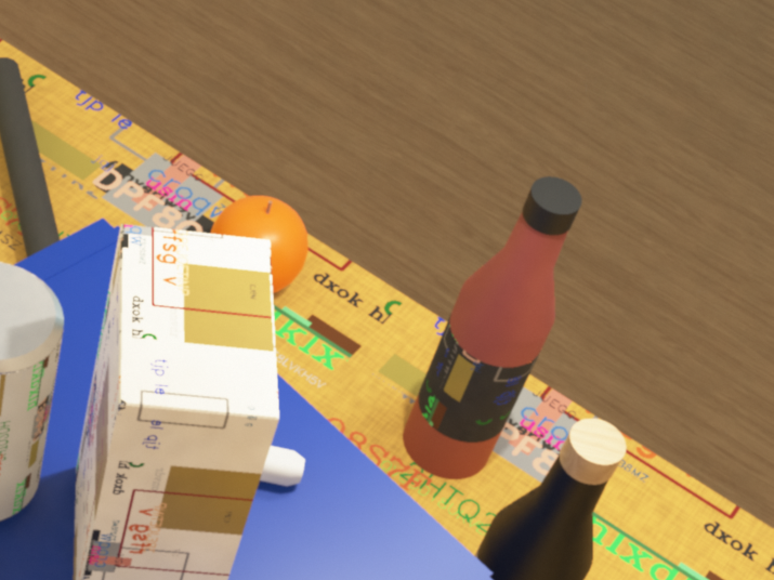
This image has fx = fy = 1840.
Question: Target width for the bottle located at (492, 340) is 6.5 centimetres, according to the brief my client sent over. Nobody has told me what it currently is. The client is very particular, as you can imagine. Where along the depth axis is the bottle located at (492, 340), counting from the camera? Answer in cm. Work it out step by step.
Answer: Actual size ≈ 5.8 cm
Endpoints: (454, 307), (541, 347)
Size in the image = √((541 - 454)² + (347 - 307)²) = 96 px
Depth = focal length · actual size / size in the image = 1840 · 5.8 / 96 = 111.2 cm
